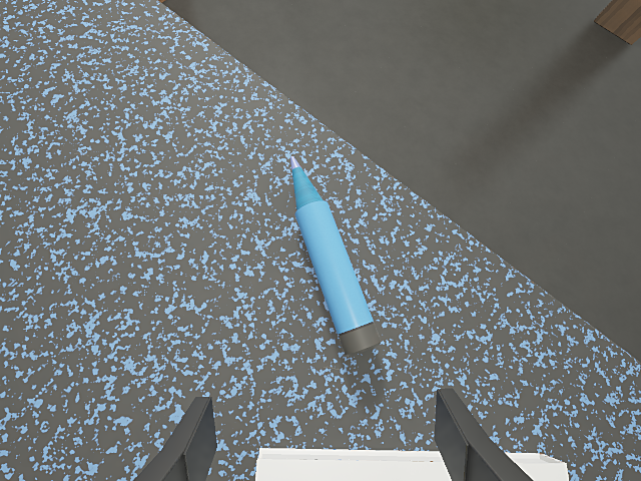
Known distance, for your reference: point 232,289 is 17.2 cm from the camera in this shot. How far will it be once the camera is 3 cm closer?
That comes to 14.2 cm.
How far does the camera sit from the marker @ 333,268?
That's 16.2 cm.
